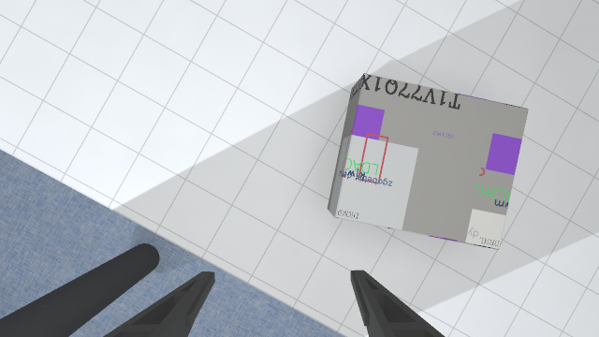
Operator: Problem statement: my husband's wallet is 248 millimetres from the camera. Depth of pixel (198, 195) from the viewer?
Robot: 233 millimetres
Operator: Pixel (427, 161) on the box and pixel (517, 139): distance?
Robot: 64 millimetres
